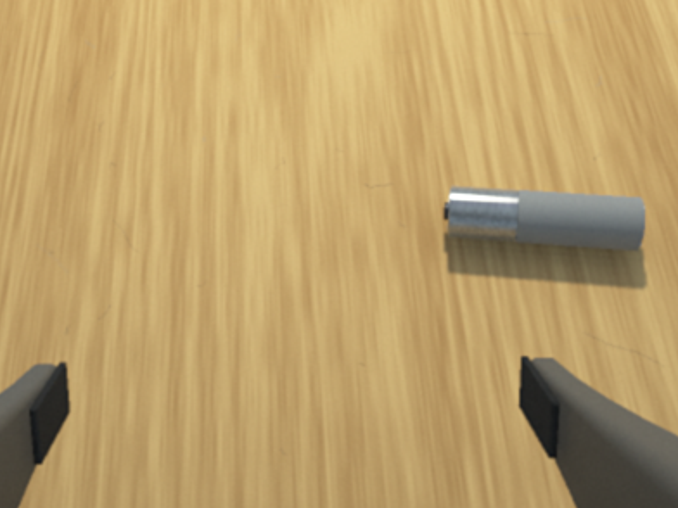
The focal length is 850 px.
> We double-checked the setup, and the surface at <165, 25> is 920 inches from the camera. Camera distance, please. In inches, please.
About 11.5 inches, going by the photo. Is 920 inches a typo?
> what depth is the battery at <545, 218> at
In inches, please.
9 inches
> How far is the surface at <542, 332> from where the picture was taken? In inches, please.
9 inches
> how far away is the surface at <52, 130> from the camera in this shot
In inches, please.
10.8 inches
